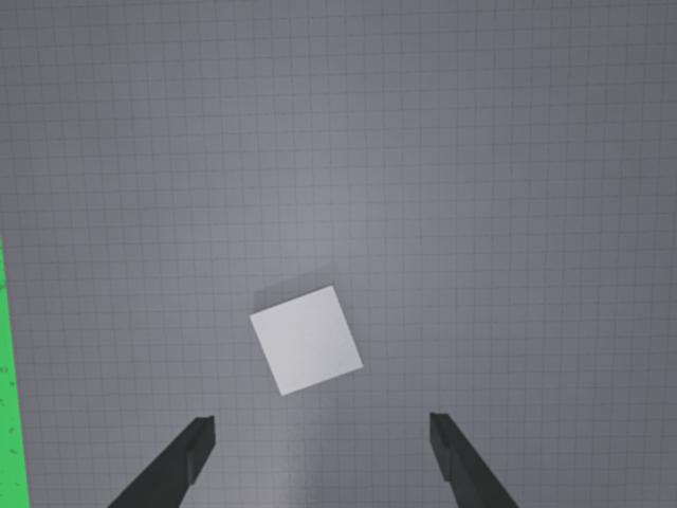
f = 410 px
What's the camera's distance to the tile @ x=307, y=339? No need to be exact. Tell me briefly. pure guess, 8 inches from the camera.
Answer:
Approximately 10 inches.
